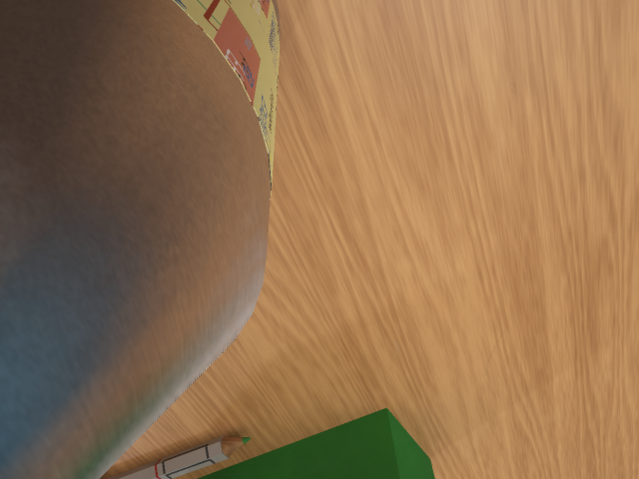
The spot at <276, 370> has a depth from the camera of 202 mm.
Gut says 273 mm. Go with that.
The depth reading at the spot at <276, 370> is 202 mm.
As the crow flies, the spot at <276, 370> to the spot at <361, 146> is 106 mm.
